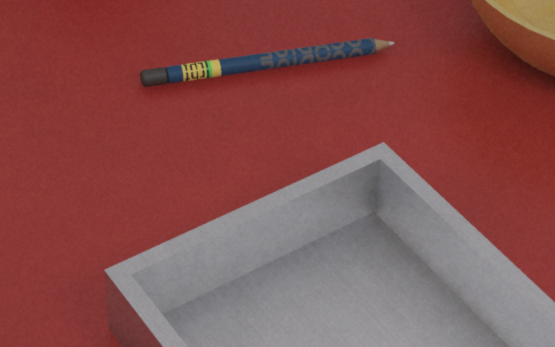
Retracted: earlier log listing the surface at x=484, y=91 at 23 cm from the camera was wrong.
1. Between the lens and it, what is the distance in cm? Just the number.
57.1
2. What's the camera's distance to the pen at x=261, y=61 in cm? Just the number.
57
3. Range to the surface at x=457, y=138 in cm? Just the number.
54.8
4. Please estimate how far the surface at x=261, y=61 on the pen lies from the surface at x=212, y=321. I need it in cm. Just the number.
14.5
